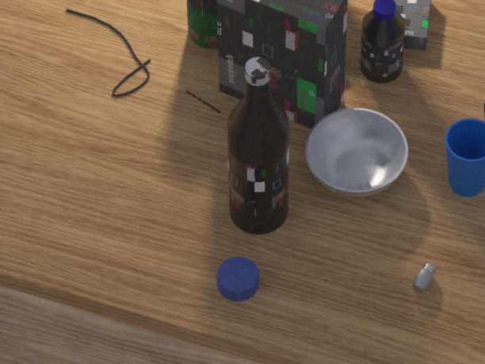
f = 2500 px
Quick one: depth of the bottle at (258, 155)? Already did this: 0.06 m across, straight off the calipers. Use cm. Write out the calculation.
Actual size = 6.0 cm (as stated)
Opposite edges: (227, 145), (288, 145)
Apparent size = 288 − 227 = 61 px
Distance from the camera = focal length × actual size ÷ apparent size = 2500 × 6.0 ÷ 61 = 245.9 cm
